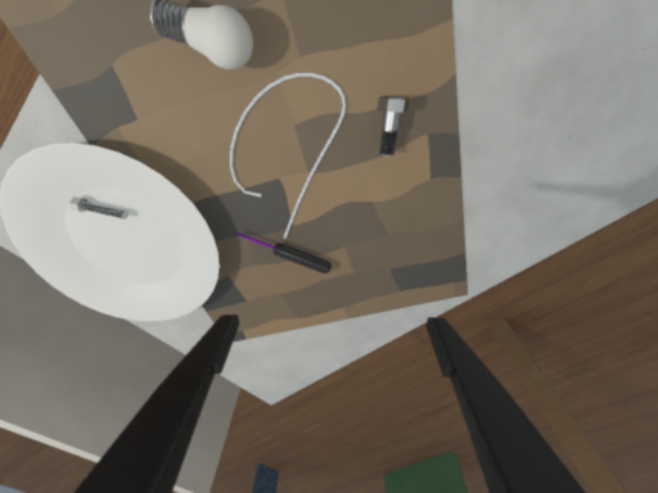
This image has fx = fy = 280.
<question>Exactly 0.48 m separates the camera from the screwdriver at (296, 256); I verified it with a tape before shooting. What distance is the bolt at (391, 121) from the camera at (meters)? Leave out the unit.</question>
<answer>0.364</answer>
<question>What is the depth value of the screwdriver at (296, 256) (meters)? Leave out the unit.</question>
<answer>0.48</answer>
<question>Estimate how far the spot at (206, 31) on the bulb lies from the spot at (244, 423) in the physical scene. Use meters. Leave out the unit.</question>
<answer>3.358</answer>
